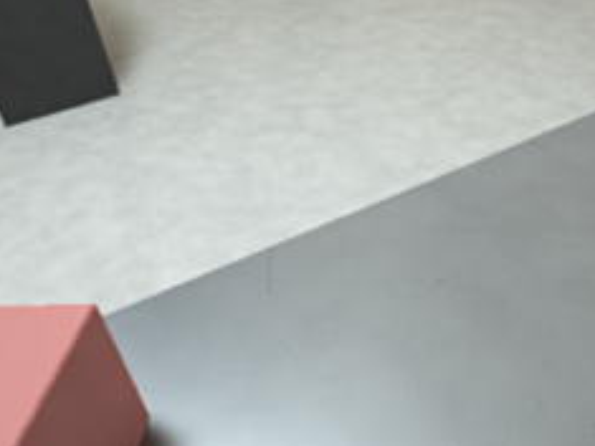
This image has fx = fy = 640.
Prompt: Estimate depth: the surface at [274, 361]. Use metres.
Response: 0.183 metres

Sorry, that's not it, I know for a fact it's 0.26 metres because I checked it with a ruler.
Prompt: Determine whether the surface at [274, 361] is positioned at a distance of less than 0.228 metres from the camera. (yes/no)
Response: no

